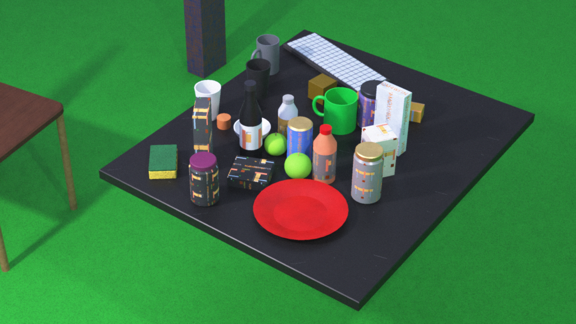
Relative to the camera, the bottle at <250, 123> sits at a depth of 2.49 metres.
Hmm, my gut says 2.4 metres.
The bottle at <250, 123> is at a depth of 2.49 metres.
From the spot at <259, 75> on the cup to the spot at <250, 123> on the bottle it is 0.29 metres.
